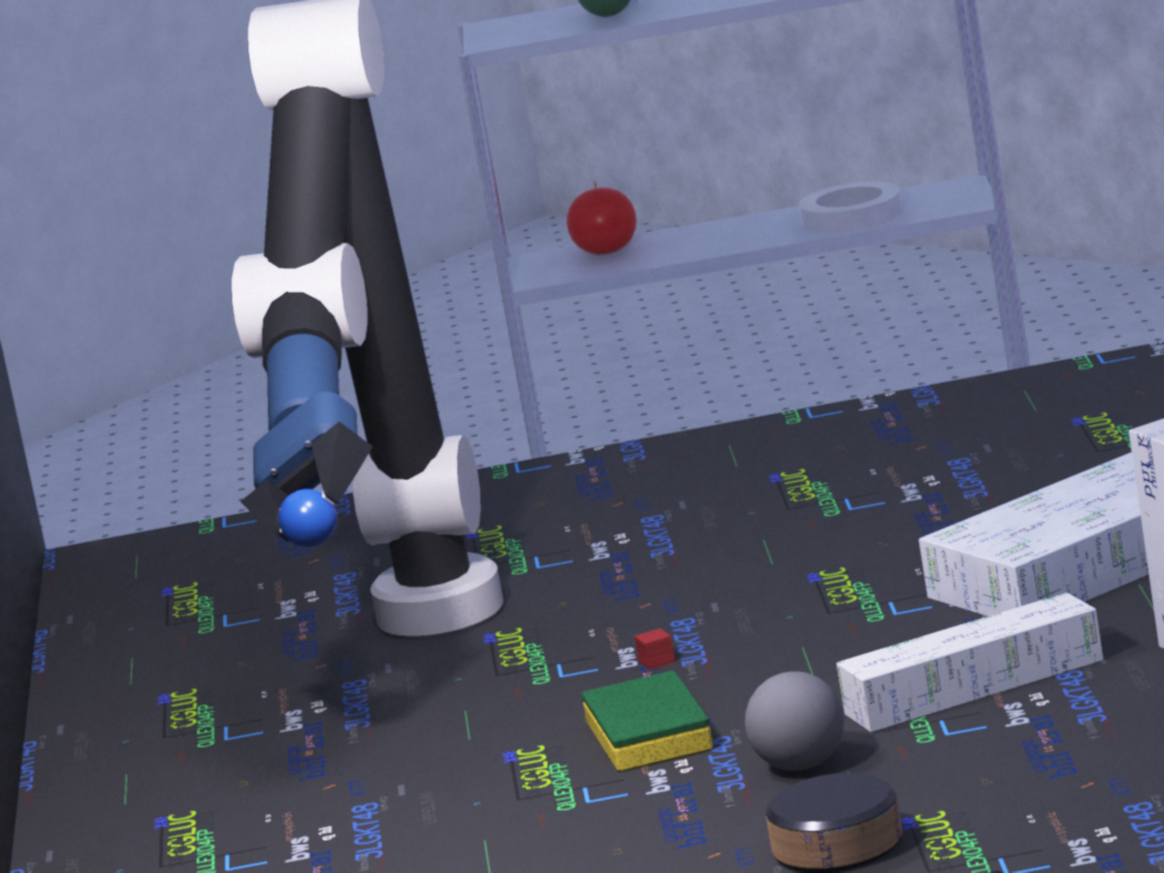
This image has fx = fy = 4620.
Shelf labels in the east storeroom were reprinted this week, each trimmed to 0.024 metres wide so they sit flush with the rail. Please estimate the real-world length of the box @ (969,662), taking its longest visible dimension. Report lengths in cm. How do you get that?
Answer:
Distance from the camera ≈ 318.7 cm
Edges: (843, 700), (1097, 623)
Apparent span = √((1097 - 843)² + (700 - 623)²) = 265 px
Actual span = distance from the camera · apparent span / focal length = 318.7 · 265 / 4620 = 18.3 cm
